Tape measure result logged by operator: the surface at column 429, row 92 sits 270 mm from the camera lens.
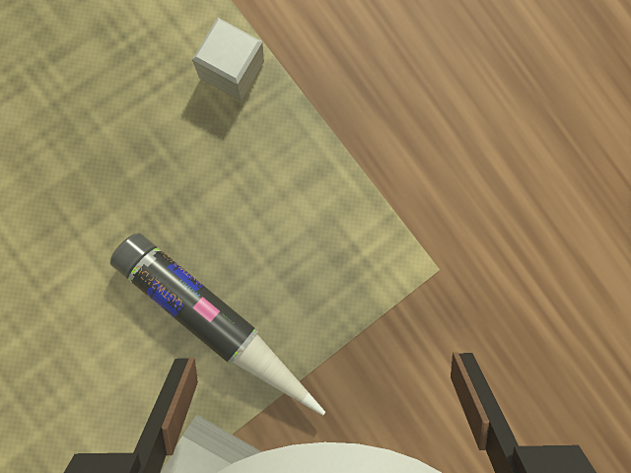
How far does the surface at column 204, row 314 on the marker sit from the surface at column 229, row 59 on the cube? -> 121 mm
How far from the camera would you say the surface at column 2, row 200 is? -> 248 mm
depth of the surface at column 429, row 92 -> 270 mm
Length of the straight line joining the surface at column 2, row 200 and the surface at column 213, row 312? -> 122 mm
